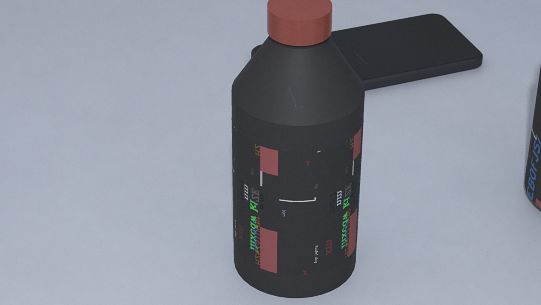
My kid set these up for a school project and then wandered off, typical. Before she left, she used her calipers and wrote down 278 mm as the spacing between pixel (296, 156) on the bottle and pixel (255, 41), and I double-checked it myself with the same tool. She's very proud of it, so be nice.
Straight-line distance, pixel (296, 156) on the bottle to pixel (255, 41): 278 mm.
